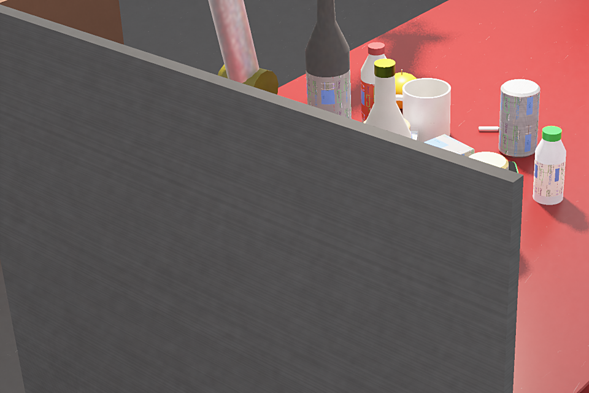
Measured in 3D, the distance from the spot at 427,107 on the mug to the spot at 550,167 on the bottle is 29 cm.
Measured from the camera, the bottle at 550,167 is 199 cm away.
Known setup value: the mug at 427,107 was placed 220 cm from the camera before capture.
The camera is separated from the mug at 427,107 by 220 cm.
